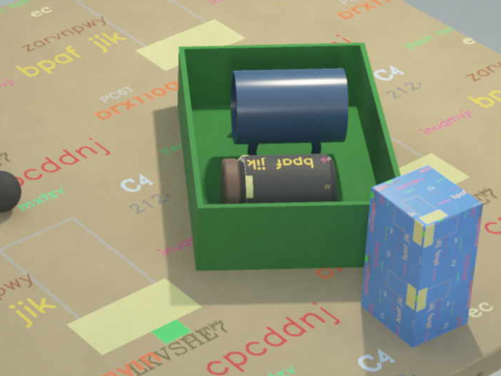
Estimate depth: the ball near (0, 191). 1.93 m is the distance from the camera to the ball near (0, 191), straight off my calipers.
1.93 m
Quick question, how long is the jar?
0.11 m
